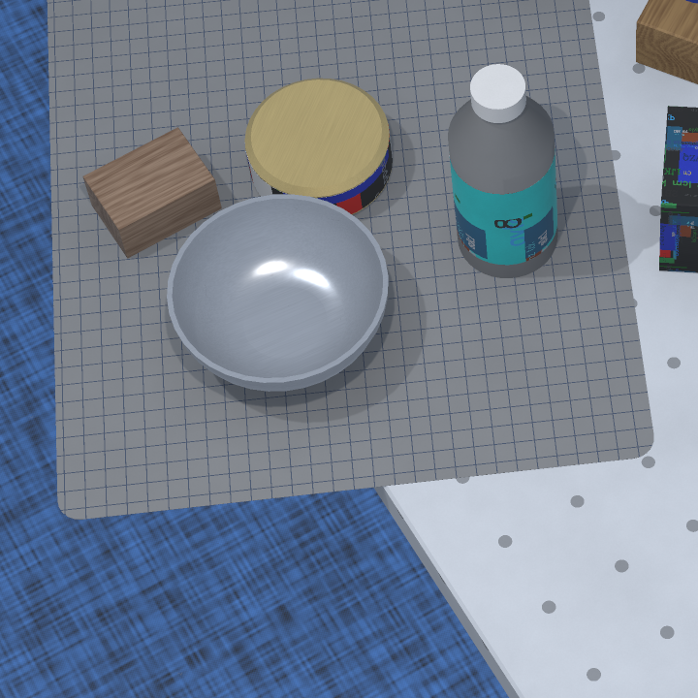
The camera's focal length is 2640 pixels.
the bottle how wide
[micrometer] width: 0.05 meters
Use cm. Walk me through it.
Actual size = 5.0 cm (your figure)
Answer: 5.0 cm
